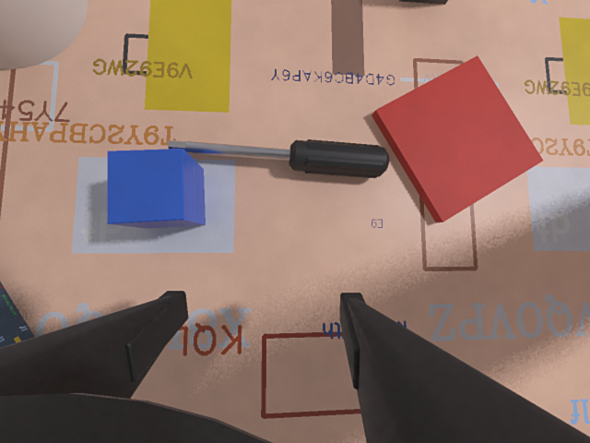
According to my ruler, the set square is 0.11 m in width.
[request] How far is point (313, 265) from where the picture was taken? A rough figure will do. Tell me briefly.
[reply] The range from the camera to point (313, 265) is 0.15 m.
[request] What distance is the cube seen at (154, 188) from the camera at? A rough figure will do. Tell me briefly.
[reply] The camera is separated from the cube seen at (154, 188) by 0.11 m.
